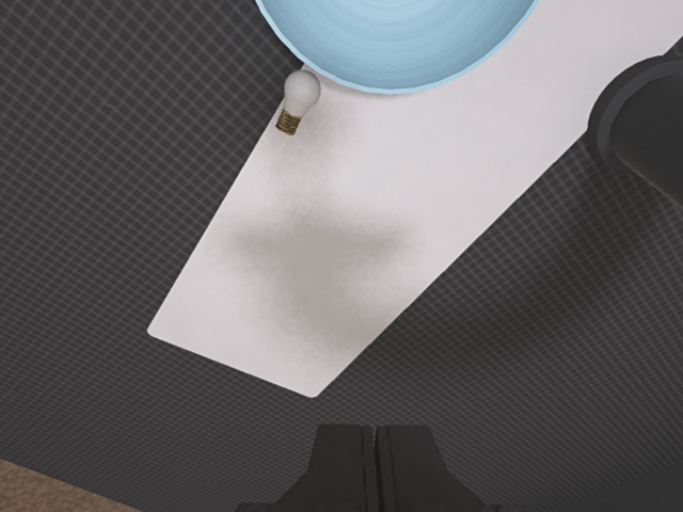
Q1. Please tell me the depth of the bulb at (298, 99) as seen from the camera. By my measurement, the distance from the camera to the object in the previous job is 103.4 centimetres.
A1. 32.4 centimetres from the camera.

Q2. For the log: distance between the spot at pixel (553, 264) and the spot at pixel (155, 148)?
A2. roughly 39.5 centimetres

